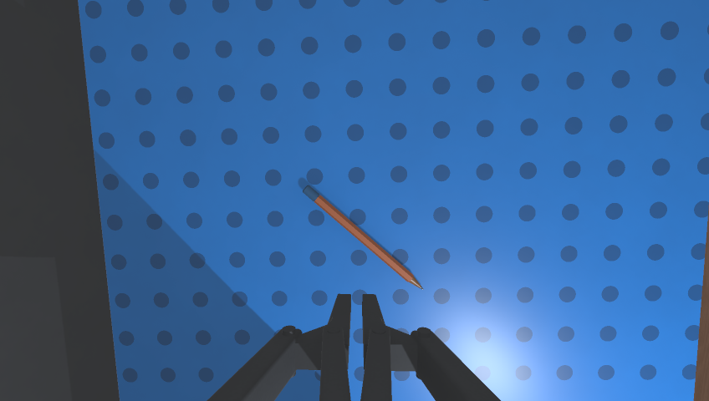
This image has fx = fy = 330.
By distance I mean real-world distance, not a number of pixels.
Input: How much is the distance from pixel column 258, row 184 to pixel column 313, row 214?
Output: approx. 59 millimetres
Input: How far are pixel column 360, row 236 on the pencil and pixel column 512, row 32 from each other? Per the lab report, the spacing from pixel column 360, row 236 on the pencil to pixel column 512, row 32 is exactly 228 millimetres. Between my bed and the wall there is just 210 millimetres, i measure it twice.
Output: 228 millimetres
